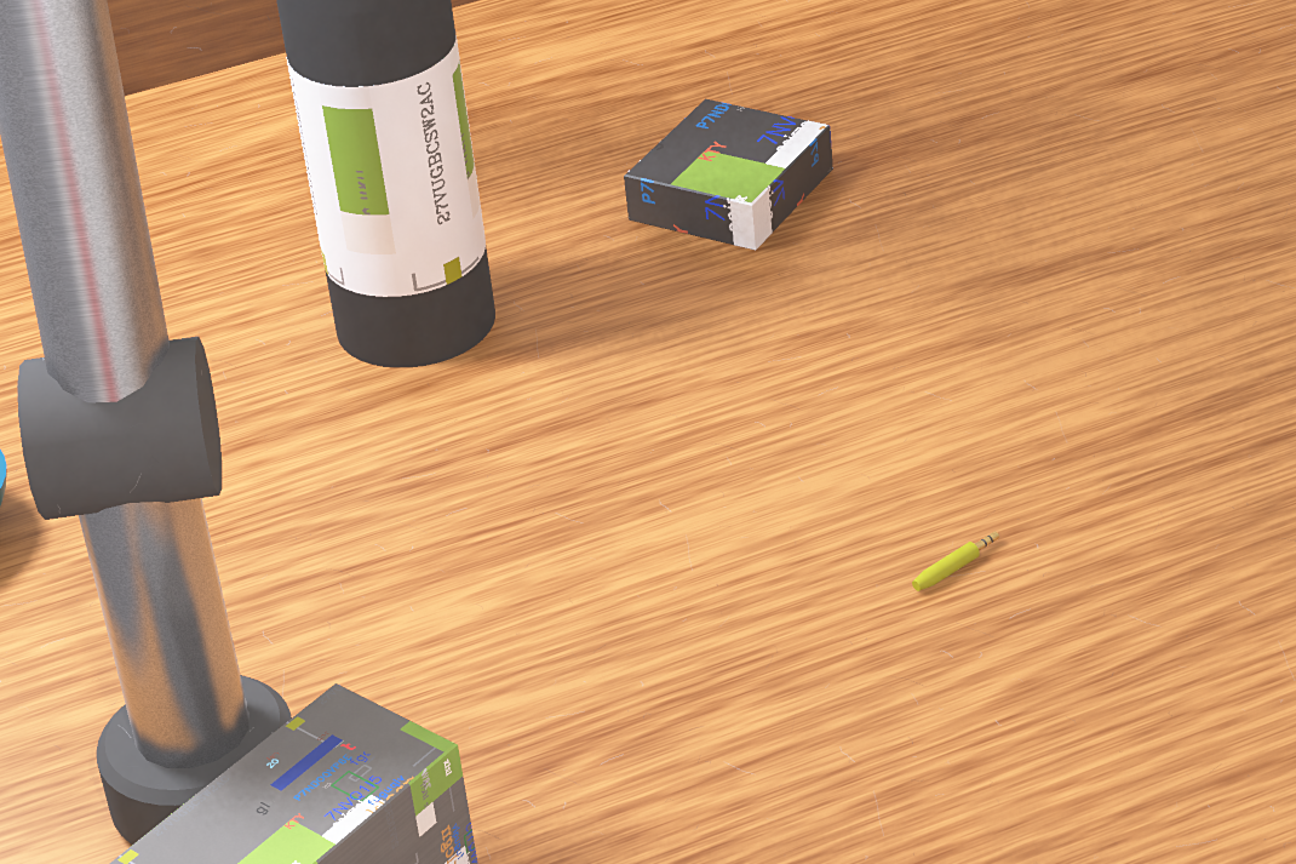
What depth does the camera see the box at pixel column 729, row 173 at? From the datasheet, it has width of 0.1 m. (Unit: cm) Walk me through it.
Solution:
Real size = 10.0 cm (from the question)
Edge pixels: (645, 156), (810, 191)
Size in the image = √((810 − 645)² + (191 − 156)²) = 169 px
Focal length ≈ 2970 px
Depth = focal length × real size / size in the image = 2970 × 10.0 / 169 = 175.7 cm
